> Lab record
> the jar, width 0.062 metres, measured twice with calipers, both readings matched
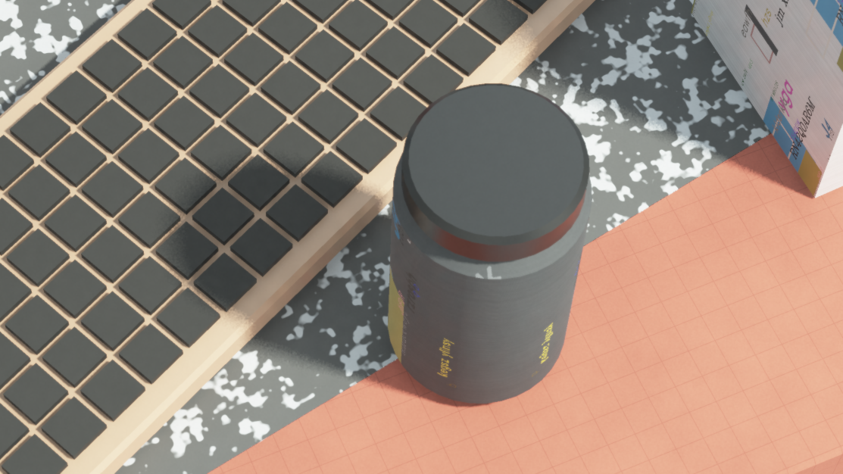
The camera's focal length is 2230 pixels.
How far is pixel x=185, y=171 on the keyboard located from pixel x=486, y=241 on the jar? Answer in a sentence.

From pixel x=185, y=171 on the keyboard to pixel x=486, y=241 on the jar it is 0.168 metres.

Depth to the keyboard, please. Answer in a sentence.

Relative to the camera, the keyboard sits at a depth of 0.818 metres.

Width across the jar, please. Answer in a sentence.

Edge to edge, the jar spans 0.062 metres.

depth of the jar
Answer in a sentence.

Measured from the camera, the jar is 0.685 metres away.

